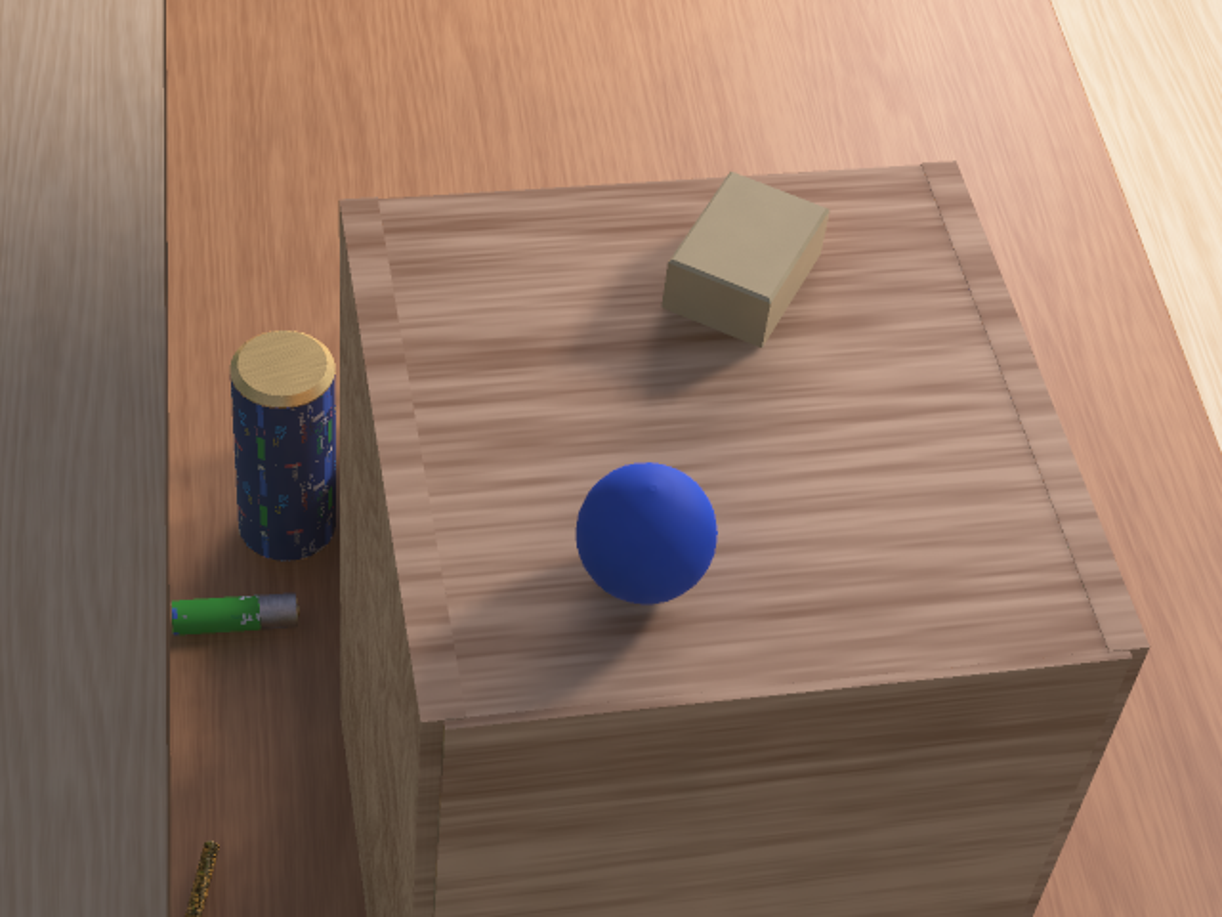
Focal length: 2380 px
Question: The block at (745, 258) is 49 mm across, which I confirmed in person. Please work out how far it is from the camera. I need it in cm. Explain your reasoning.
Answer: True size ≈ 4.9 cm (as stated)
Edges: (687, 235), (802, 281)
Apparent size = √((802 − 687)² + (281 − 235)²) = 124 px
Distance = focal length × true size ÷ apparent size = 2380 × 4.9 ÷ 124 = 94.0 cm
